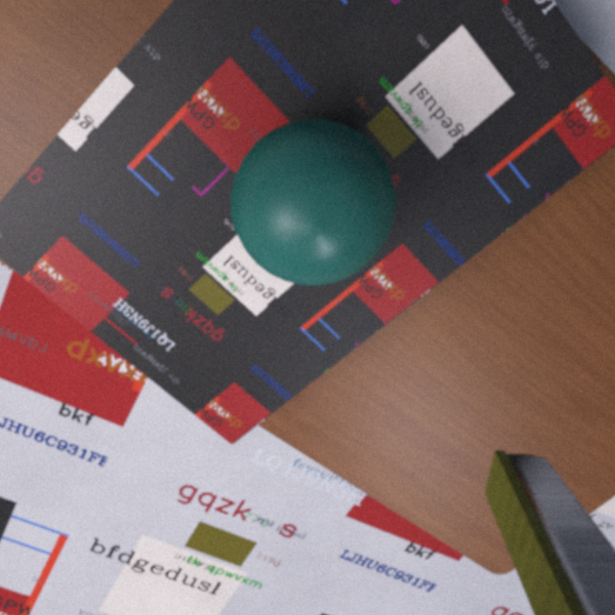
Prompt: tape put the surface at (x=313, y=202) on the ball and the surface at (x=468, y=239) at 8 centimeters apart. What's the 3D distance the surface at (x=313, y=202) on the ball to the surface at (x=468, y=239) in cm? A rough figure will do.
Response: Using the given value, 8 centimeters.

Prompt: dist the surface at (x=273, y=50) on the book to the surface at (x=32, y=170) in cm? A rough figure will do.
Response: It comes to 9 centimeters.

